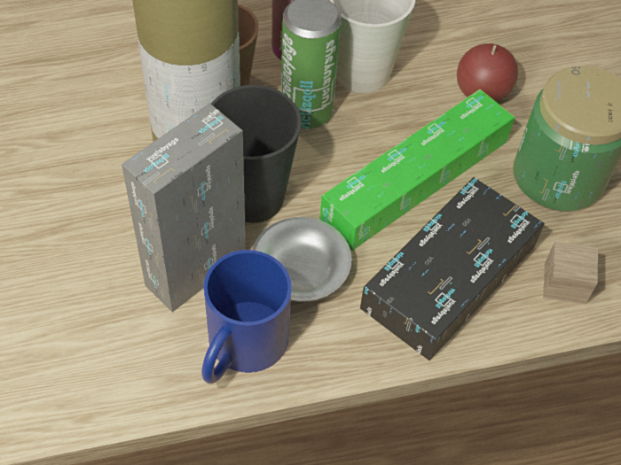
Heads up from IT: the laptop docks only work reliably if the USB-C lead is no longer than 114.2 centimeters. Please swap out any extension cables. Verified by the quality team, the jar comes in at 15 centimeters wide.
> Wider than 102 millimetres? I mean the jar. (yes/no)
yes
